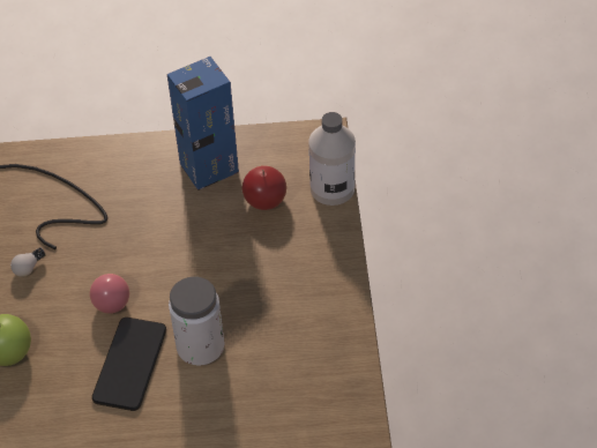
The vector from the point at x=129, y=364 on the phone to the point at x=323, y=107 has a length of 4.4 ft.
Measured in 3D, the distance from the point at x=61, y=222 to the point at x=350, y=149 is 1.5 ft.
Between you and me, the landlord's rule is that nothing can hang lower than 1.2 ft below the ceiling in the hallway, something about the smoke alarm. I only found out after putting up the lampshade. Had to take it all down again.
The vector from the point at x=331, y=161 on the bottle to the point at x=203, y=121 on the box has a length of 0.6 ft.
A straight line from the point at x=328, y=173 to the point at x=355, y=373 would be 1 ft long.
